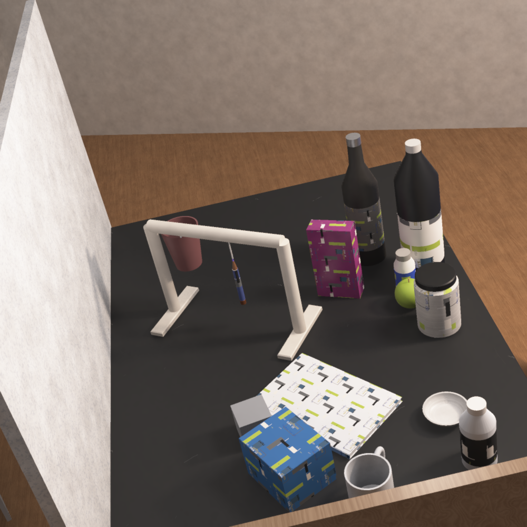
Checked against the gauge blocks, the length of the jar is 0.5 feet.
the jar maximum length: 0.5 feet.
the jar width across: 0.3 feet.
